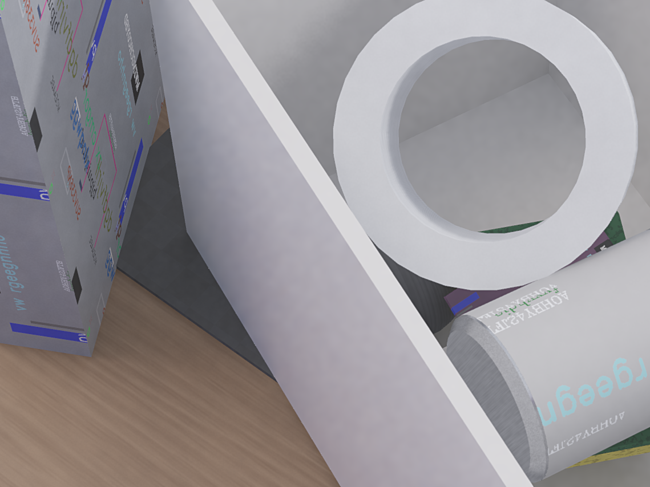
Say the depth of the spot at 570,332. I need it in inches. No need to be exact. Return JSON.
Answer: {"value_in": 28}
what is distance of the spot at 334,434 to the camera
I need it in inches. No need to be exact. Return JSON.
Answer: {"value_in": 32}
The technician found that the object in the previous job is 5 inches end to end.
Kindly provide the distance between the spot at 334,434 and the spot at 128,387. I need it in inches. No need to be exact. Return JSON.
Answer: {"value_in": 5}
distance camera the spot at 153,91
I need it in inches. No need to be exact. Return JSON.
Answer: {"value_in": 37}
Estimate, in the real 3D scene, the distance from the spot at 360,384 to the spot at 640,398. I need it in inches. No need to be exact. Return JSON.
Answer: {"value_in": 4}
